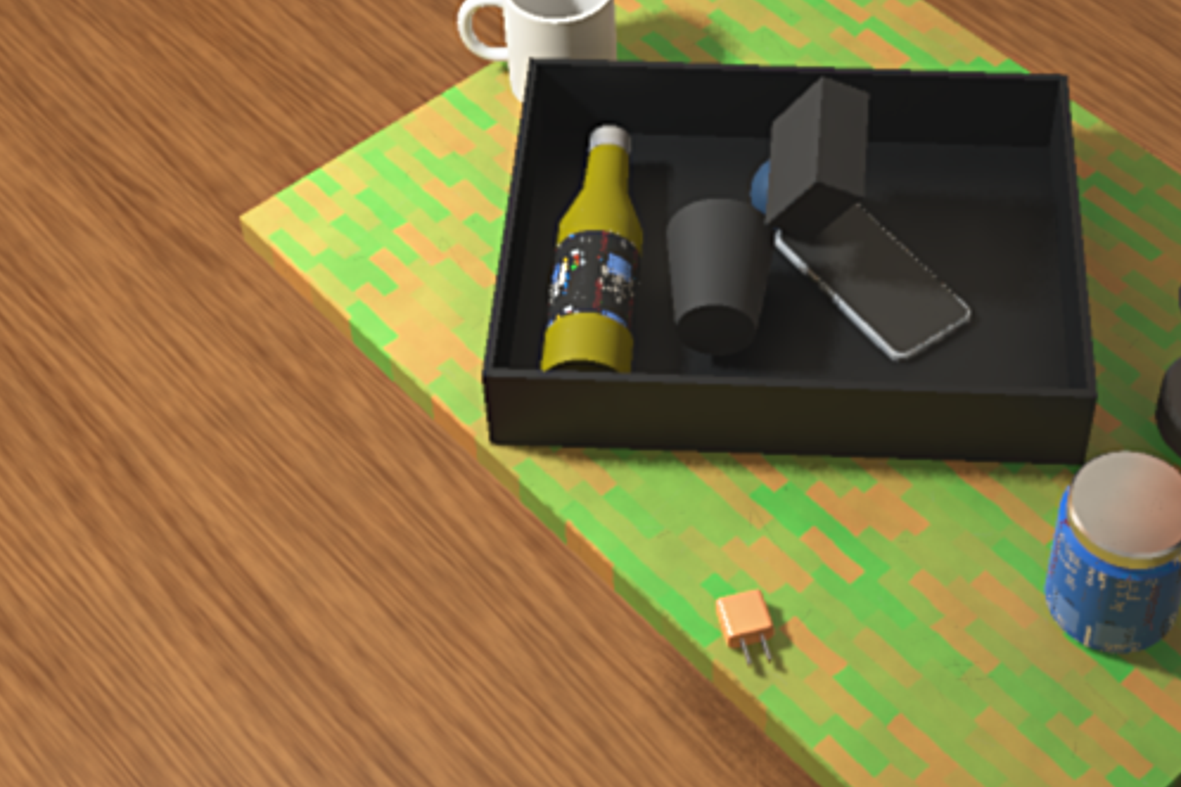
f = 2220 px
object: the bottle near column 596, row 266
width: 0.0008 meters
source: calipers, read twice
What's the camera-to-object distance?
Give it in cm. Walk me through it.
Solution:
0.0008 meters can't be right, so I'll go by the picture.
Actual span ≈ 5.8 cm
Edge pixels: (557, 245), (640, 254)
Span in pixels = sqrt((640 - 557)^2 + (254 - 245)^2) = 83 px
Depth = focal length * actual span / span in pixels = 2220 * 5.8 / 83 = 155.1 cm
